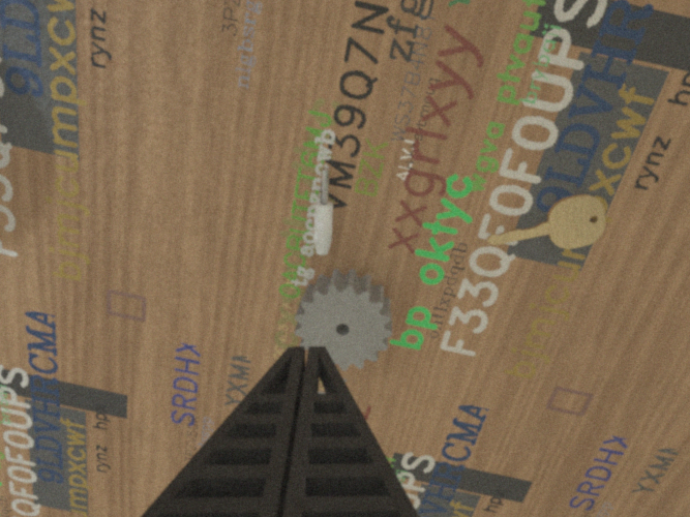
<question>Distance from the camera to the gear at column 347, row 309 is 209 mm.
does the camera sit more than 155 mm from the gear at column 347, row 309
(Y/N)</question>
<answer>Y</answer>
